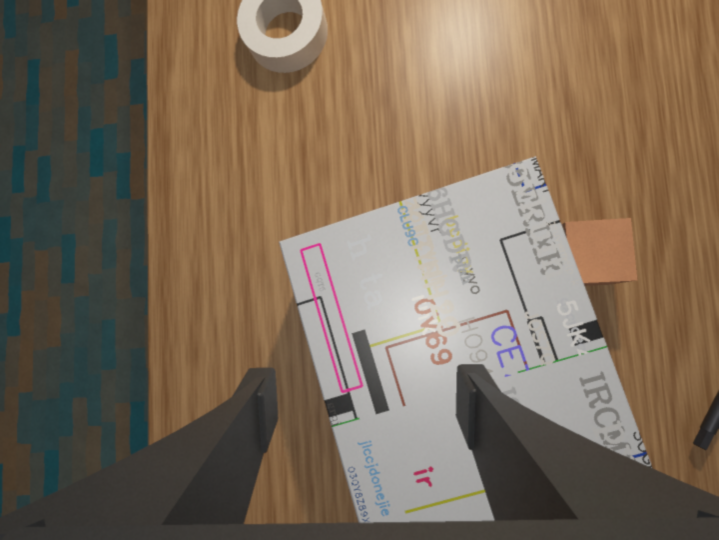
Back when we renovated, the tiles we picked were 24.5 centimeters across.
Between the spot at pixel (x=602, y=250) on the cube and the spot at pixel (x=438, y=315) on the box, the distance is 10 centimeters.
